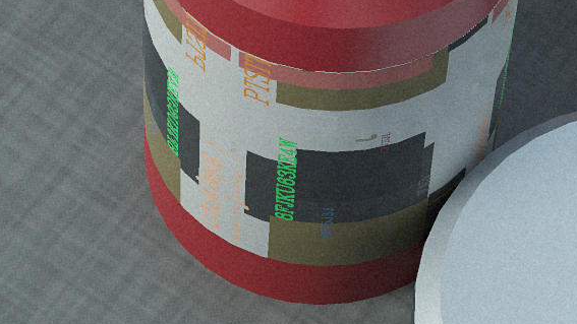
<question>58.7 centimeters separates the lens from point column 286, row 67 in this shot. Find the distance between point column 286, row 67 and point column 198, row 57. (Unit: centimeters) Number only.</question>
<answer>1.9</answer>
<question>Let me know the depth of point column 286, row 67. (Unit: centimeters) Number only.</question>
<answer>58.7</answer>
